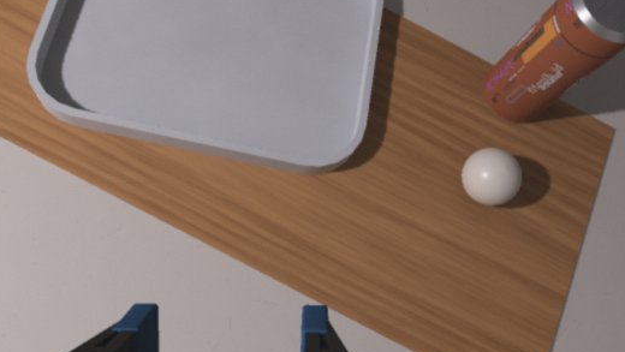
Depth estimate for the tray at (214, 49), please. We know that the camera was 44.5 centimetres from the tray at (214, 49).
44.5 centimetres
